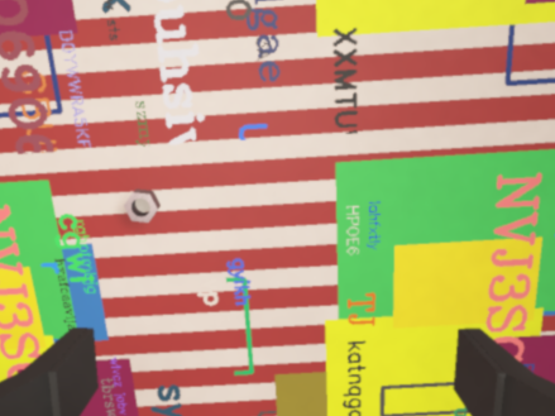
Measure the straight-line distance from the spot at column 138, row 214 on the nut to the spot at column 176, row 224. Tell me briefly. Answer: Around 0.022 meters.
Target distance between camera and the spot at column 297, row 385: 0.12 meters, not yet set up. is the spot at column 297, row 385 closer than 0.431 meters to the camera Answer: Yep.
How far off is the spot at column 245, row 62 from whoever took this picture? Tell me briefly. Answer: I'd say 0.244 meters.
